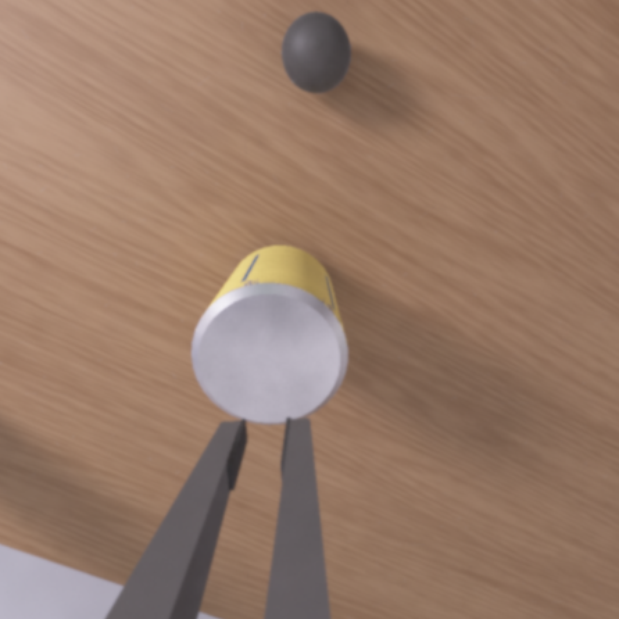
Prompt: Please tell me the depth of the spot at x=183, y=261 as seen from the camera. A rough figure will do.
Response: About 11 inches.

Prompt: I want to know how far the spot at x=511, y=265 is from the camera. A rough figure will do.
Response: Looks like 11 inches.

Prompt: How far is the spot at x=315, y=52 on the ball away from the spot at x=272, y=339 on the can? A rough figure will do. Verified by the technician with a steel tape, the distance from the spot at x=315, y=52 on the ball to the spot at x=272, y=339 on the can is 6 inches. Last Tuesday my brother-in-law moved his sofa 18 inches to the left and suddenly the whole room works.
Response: 6 inches

